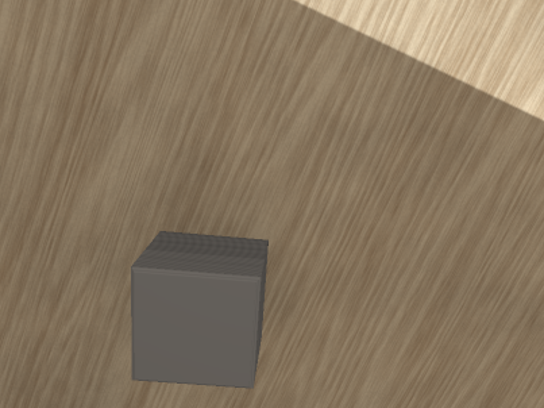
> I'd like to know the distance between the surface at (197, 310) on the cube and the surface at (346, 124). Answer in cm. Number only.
7.4
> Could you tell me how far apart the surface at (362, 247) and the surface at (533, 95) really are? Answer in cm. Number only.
7.4
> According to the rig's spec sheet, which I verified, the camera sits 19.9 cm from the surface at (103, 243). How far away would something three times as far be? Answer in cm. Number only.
59.7
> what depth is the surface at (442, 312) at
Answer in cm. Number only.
19.8
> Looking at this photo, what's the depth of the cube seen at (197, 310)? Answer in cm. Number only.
16.4
